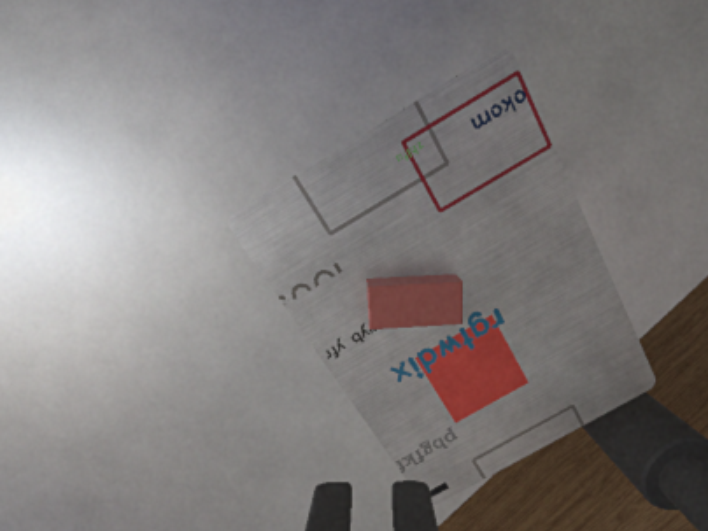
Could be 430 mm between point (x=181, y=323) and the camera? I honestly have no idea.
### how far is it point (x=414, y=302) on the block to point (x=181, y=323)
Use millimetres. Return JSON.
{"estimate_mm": 206}

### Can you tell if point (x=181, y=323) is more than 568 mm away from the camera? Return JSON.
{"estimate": false}

